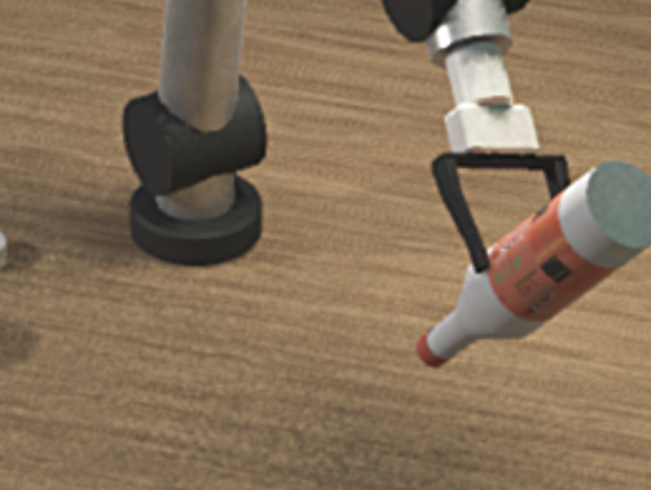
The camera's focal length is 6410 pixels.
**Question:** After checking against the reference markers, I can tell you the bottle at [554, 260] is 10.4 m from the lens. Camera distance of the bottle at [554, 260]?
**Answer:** 10.4 m.

